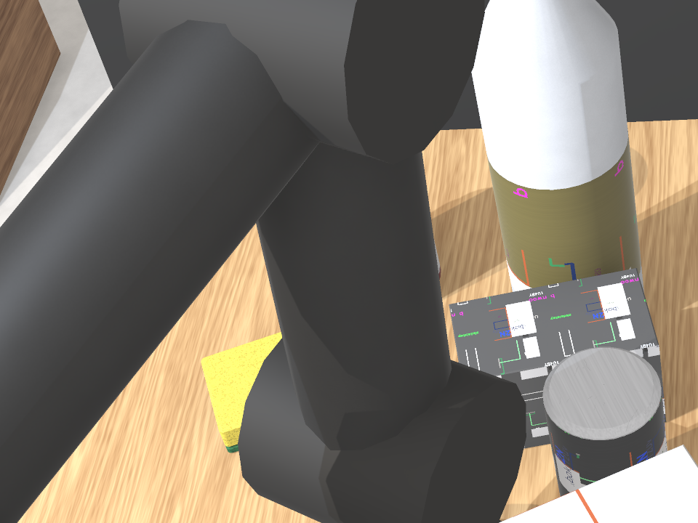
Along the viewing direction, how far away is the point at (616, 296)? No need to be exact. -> 99 centimetres
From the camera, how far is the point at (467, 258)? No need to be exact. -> 115 centimetres
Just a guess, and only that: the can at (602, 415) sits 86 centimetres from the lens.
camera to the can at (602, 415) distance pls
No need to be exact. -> 88 centimetres
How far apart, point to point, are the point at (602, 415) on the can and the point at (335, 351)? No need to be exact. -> 22 centimetres
